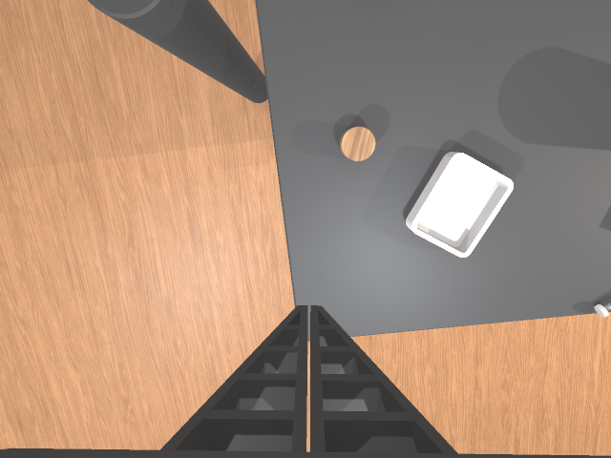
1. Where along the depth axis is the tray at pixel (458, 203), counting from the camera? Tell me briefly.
I'd say 41.2 centimetres.
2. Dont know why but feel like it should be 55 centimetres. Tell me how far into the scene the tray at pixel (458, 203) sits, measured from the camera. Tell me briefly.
It's about 41.2 centimetres away.
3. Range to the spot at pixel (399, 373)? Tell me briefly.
Close to 153.4 centimetres.
